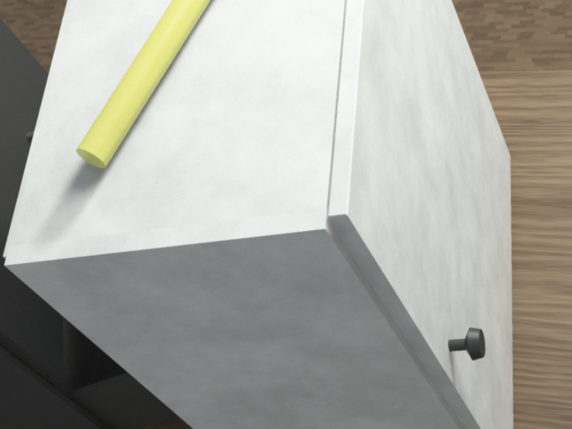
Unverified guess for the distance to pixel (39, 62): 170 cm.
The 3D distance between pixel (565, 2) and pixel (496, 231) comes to 157.8 cm.
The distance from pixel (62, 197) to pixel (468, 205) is 42.8 cm.
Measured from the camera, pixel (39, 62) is 323.5 cm away.
